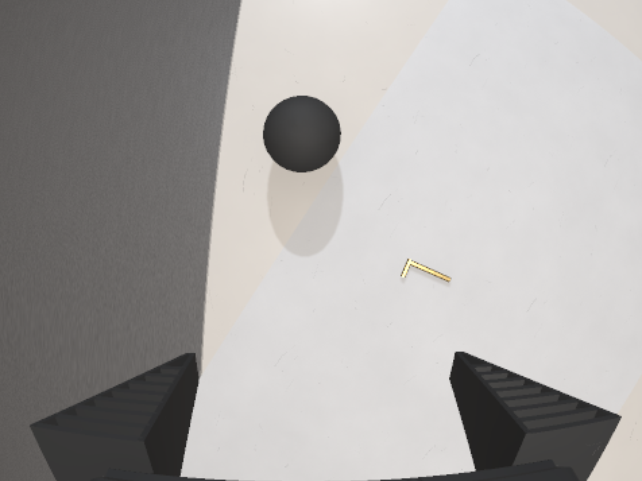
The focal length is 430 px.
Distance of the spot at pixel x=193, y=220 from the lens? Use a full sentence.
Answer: The depth of the spot at pixel x=193, y=220 is 1.116 meters.
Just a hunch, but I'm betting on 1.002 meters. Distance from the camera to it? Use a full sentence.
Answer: Measured from the camera, the spot at pixel x=193, y=220 is 1.116 meters away.
